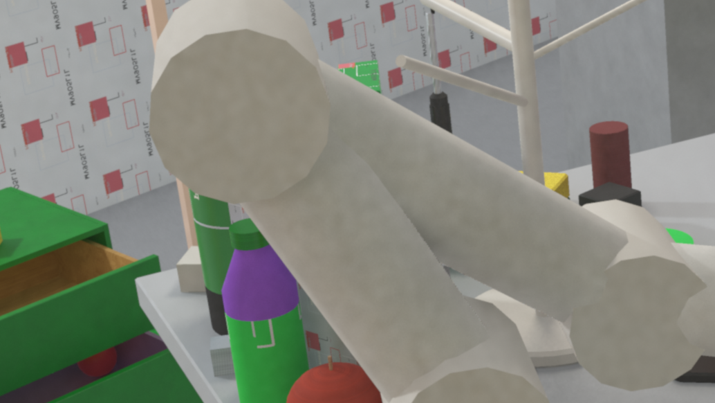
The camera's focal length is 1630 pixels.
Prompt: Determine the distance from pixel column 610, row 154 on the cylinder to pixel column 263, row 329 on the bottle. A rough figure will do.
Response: They're about 46 centimetres apart.

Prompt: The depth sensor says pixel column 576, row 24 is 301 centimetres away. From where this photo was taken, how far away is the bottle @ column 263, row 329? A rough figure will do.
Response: Depth: 117 centimetres.

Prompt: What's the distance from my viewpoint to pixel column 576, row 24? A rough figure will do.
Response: The answer is 301 centimetres.

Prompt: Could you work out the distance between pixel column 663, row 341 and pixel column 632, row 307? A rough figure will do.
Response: I get 3 centimetres.

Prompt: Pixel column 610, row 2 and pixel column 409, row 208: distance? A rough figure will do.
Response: Straight line: 204 centimetres.

